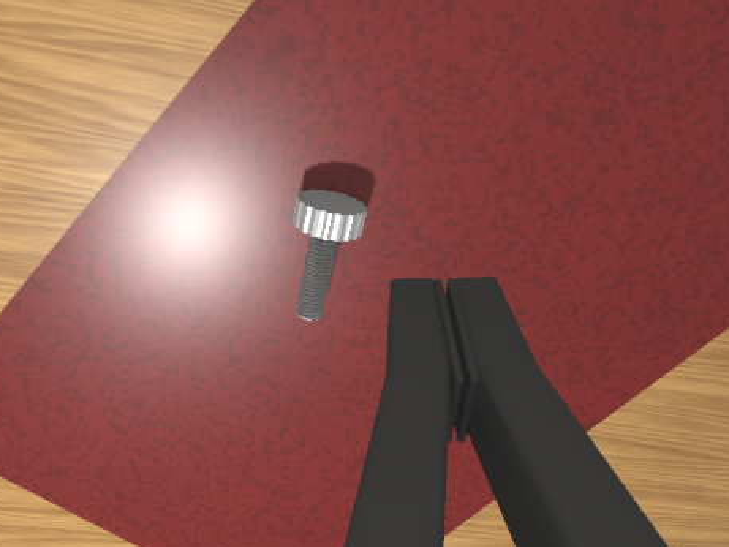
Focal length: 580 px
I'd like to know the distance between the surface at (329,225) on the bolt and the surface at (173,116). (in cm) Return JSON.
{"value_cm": 7.5}
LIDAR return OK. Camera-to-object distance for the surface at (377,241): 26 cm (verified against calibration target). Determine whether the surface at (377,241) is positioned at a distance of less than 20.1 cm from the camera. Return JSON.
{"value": false}
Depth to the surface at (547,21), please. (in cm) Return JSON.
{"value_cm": 22.8}
